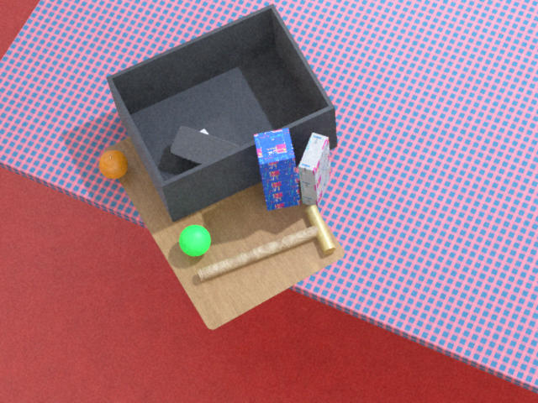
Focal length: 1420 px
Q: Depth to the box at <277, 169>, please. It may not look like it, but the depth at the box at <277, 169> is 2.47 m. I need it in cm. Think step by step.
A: Depth = 247.0 cm (from the question)
There's nothing to calculate: the depth is 247.0 cm.
